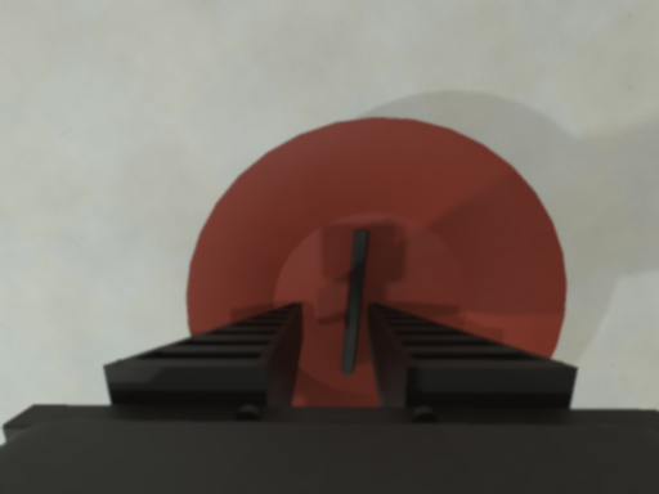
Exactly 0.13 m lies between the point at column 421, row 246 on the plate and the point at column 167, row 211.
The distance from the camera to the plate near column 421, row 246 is 0.12 m.
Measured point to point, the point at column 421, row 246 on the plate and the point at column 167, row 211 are 0.13 m apart.
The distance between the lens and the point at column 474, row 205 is 0.11 m.
